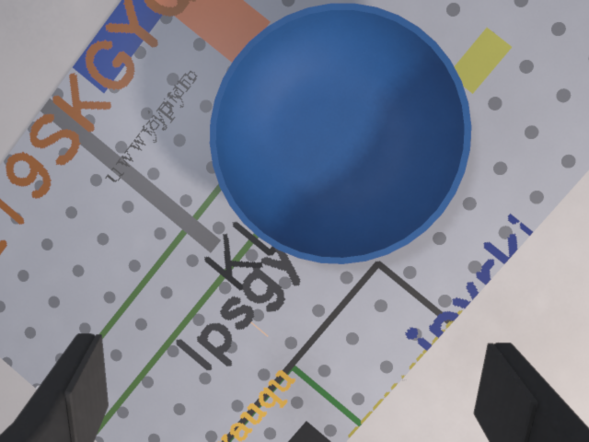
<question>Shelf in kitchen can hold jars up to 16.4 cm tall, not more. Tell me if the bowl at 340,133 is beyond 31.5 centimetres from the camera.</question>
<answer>No</answer>
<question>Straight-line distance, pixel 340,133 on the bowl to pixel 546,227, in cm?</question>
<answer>11.3 centimetres</answer>
